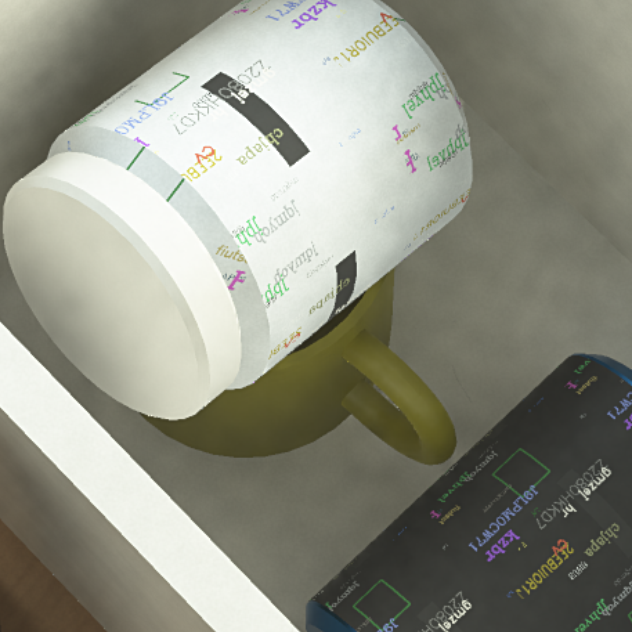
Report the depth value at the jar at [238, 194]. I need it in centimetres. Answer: 77
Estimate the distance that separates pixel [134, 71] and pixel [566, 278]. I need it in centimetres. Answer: 14.6
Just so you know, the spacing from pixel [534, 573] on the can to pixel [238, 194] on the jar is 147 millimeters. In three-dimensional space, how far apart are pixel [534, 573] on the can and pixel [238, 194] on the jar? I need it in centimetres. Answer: 14.7
